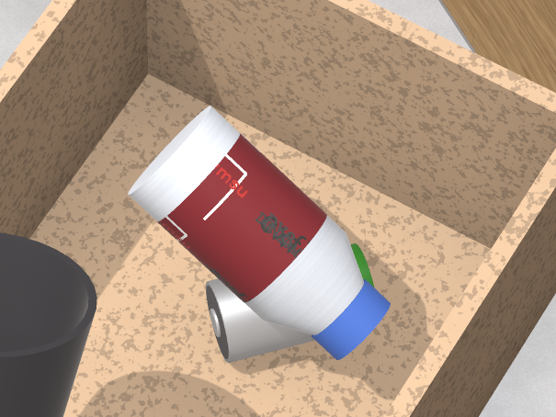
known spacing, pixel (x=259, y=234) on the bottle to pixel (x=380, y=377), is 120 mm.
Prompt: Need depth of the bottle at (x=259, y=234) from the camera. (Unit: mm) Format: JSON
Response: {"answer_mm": 1464}

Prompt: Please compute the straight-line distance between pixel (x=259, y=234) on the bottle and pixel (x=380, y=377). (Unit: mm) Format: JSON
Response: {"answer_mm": 120}

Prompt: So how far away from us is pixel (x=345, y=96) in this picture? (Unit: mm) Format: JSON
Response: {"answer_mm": 1540}

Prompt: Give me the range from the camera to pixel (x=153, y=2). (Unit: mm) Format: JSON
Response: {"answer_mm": 1567}

